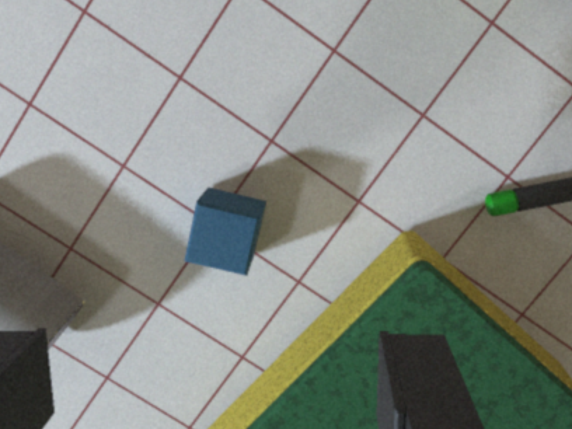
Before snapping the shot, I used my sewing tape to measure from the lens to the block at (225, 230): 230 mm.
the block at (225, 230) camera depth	230 mm
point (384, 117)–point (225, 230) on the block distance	78 mm
